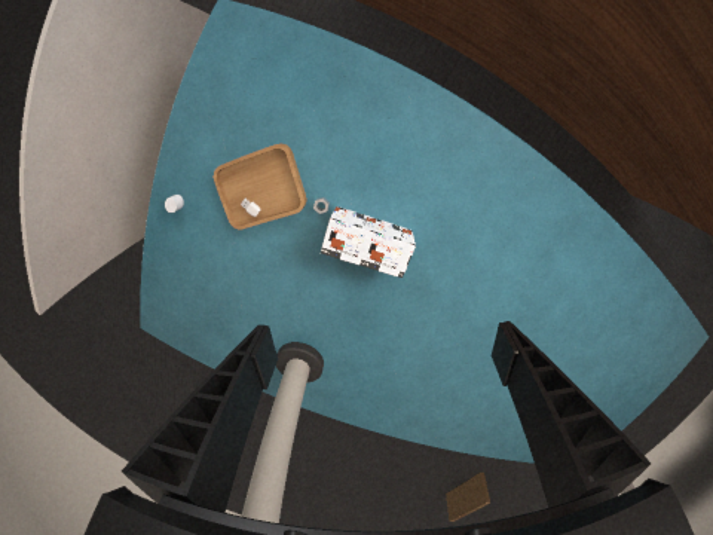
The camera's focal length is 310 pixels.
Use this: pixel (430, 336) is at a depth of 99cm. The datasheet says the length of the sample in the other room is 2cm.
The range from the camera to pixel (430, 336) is 99cm.
